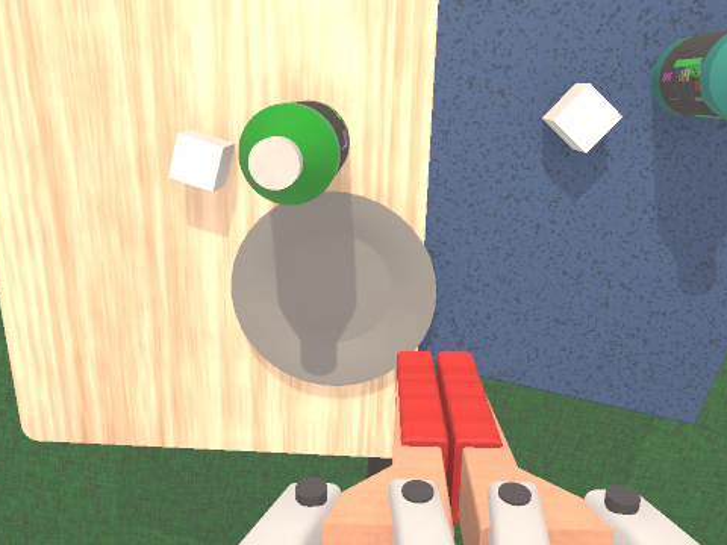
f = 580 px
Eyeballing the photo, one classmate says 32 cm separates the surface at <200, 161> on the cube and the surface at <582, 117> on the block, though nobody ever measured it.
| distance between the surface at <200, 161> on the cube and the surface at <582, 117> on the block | 29 cm |
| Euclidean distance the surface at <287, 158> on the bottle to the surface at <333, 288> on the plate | 20 cm |
